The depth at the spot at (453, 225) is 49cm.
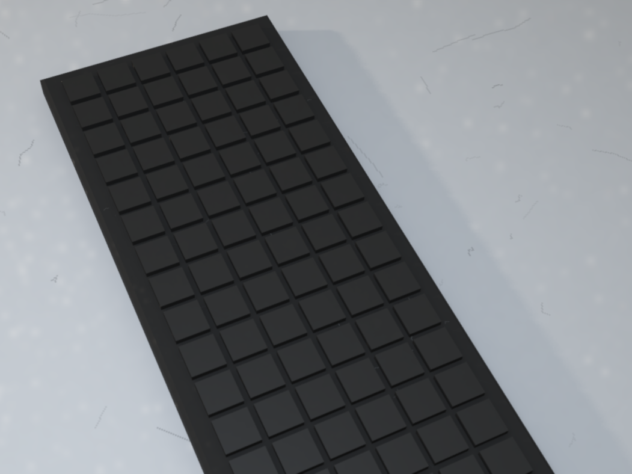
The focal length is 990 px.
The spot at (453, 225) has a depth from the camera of 49cm.
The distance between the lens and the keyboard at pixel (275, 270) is 45.4cm.
